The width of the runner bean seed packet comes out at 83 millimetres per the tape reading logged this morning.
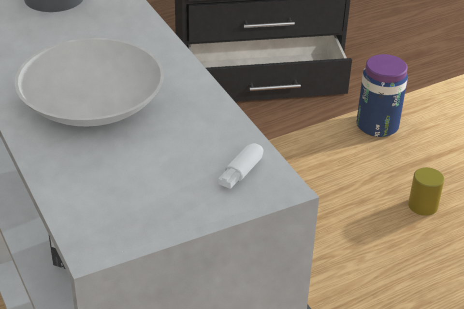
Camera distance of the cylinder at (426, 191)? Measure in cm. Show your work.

True span ≈ 4.6 cm
Edges: (411, 188), (440, 194)
Span in the image = √((440 - 411)² + (194 - 188)²) = 30 px
Focal length ≈ 880 px
Depth = focal length × true span / span in the image = 880 × 4.6 / 30 = 134.9 cm
